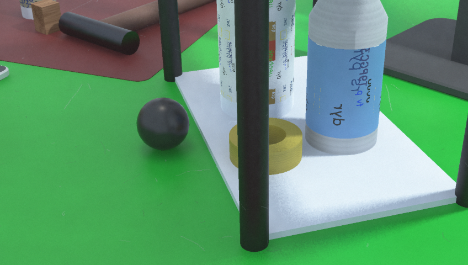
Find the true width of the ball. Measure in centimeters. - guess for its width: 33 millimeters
4.2 cm.
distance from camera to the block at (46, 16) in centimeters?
77.2 cm.
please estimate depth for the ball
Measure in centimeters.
51.1 cm.
